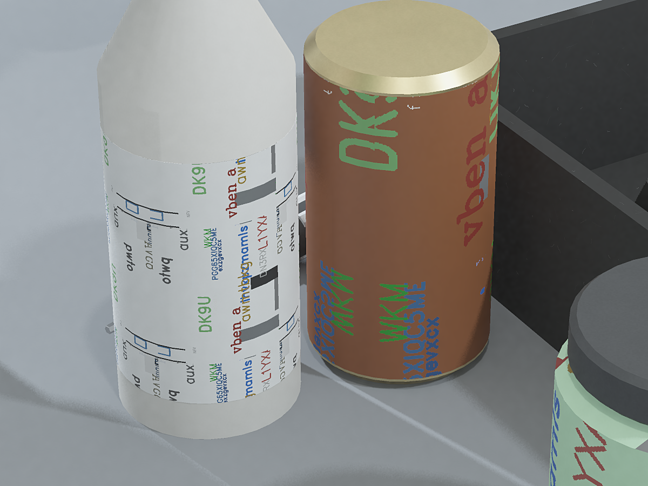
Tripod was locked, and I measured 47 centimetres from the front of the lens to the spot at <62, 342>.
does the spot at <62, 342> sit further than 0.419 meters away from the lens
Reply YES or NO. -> YES
